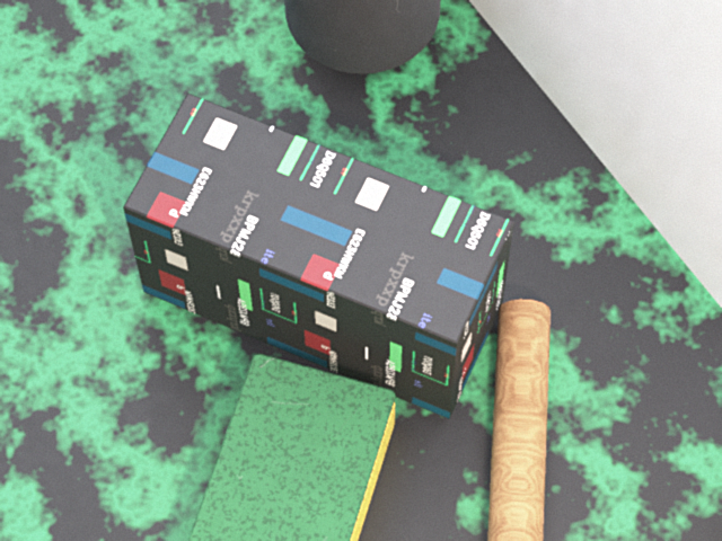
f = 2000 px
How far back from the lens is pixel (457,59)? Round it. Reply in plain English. Pixel (457,59) is at a depth of 41in.
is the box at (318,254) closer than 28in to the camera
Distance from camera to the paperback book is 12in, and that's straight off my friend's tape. no
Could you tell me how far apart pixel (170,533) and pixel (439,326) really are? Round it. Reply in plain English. Straight-line distance, pixel (170,533) to pixel (439,326): 7in.
